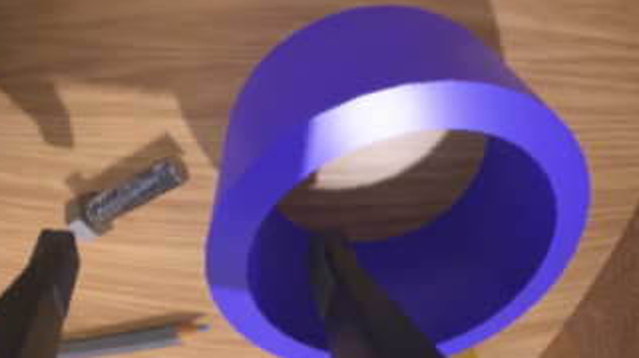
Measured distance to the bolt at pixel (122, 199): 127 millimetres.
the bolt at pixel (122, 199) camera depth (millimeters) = 127
